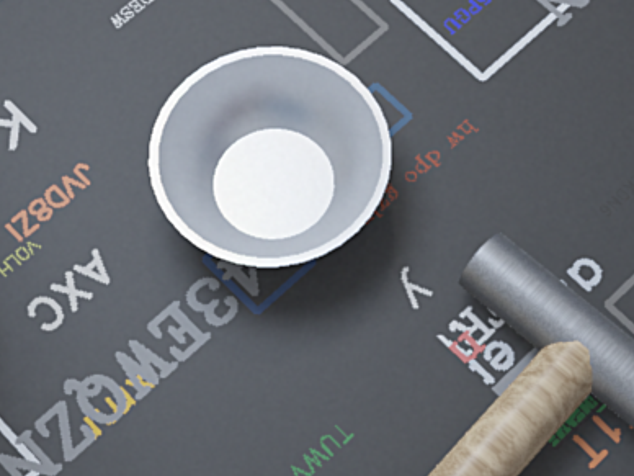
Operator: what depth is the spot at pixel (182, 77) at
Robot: 70.7 centimeters.
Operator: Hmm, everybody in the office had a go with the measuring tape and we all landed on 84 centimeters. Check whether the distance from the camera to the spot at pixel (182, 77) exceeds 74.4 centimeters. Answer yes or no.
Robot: Yes.
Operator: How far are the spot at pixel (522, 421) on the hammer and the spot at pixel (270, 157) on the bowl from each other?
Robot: 18.6 centimeters.
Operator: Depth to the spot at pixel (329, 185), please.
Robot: 80.9 centimeters.
